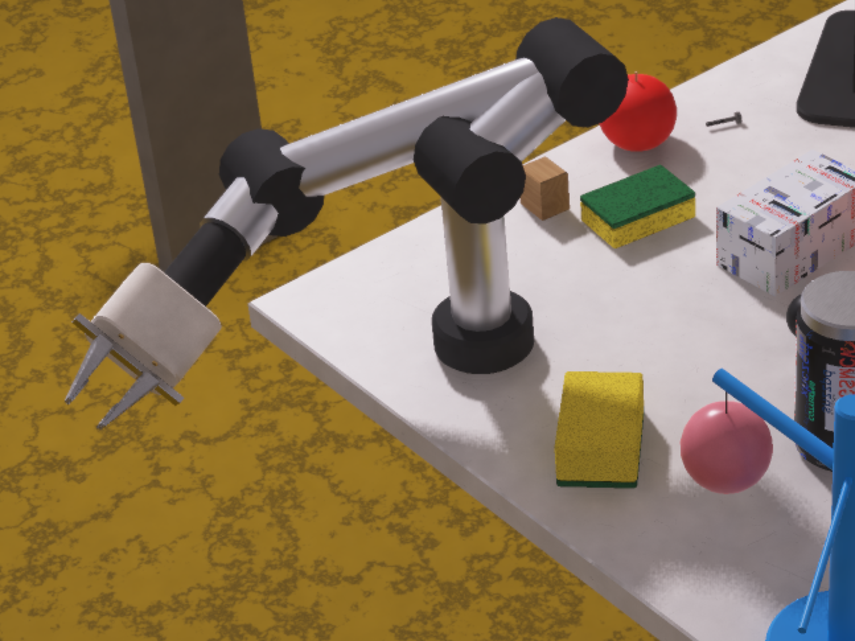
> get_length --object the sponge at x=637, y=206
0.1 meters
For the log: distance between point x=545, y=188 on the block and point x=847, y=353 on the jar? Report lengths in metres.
roughly 0.46 meters
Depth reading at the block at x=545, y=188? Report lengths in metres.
roughly 2.04 meters
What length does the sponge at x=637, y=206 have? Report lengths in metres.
0.1 meters
